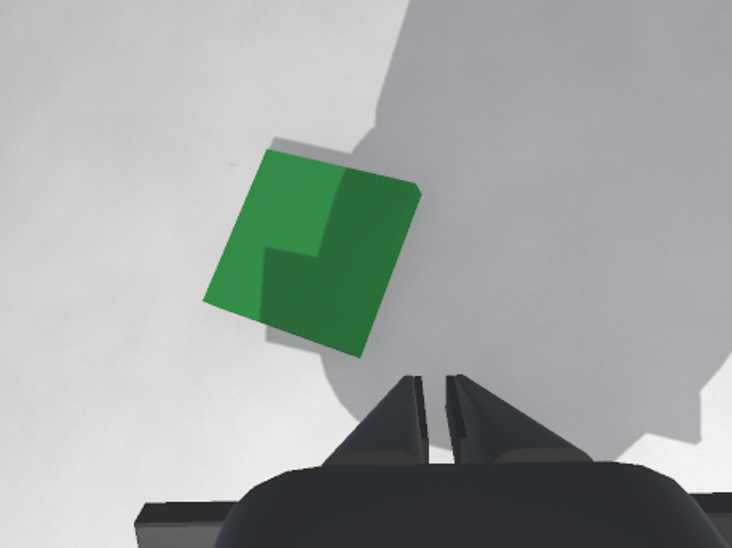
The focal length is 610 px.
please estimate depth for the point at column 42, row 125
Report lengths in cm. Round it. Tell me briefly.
About 24 cm from the camera.
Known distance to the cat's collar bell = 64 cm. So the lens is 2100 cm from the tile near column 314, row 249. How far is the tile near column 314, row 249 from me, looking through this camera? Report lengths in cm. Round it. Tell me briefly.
Roughly 18 cm. The 2100 cm figure must have the wrong number or unit.
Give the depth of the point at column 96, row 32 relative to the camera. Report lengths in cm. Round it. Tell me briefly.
Roughly 25 cm.
